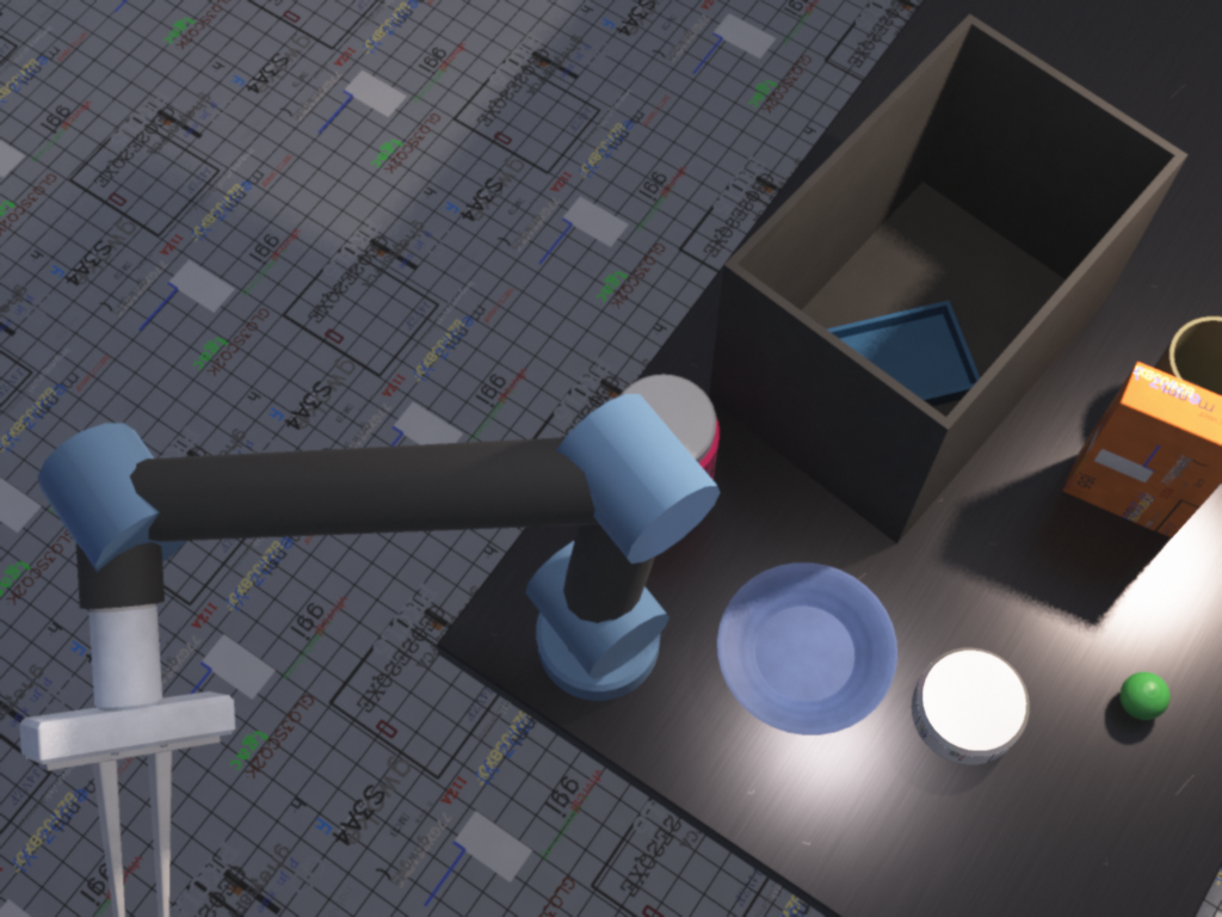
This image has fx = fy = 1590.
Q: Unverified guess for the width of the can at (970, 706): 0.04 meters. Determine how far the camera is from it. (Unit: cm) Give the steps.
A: True span ~ 8.4 cm
Endpoints: (929, 665), (1010, 746)
Span in the image = sqrt((1010 - 929)**2 + (746 - 665)**2) = 115 px
Depth = focal length * true span / span in the image = 1590 * 8.4 / 115 = 116.1 cm
